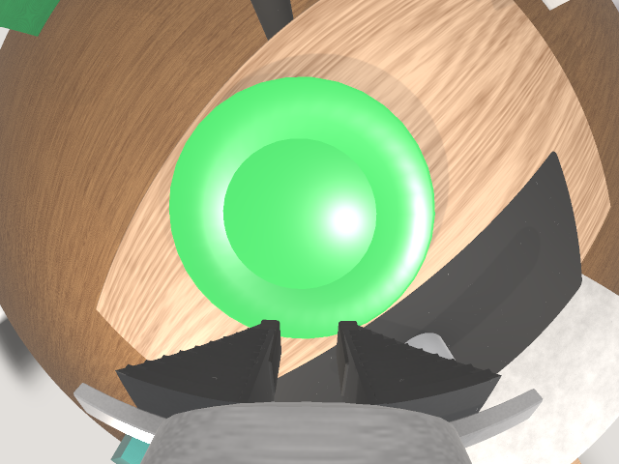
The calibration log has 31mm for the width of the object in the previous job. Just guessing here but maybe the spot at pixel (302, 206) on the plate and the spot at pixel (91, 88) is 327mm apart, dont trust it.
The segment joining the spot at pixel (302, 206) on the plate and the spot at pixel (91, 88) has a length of 1462mm.
